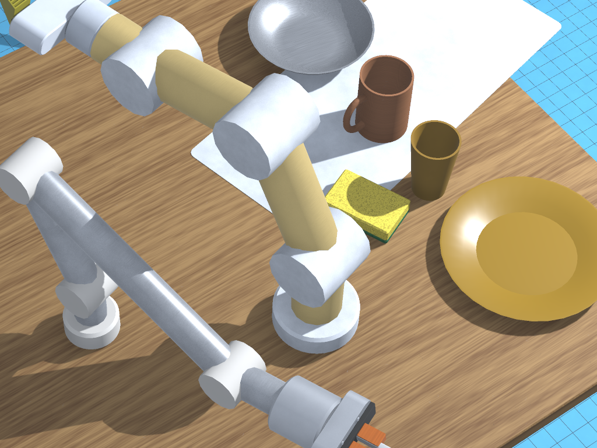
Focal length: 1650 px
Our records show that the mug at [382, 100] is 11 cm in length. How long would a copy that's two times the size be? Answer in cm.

22 cm

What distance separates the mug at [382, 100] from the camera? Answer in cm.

202 cm

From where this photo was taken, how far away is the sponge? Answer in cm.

200 cm

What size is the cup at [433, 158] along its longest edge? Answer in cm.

10 cm

